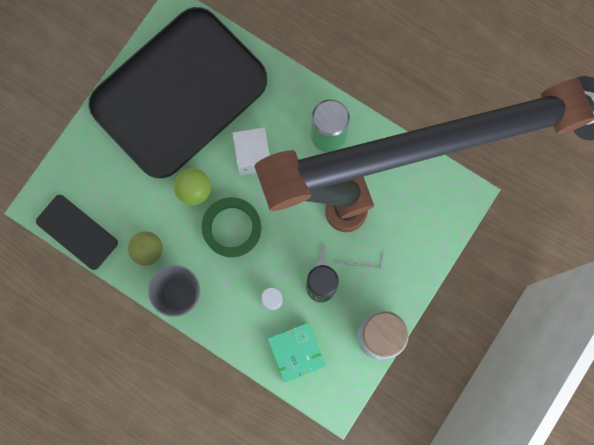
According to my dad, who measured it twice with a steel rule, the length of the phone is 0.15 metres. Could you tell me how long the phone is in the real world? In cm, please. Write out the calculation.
True span ≈ 15.0 cm (given)
So the length is 15.0 cm.
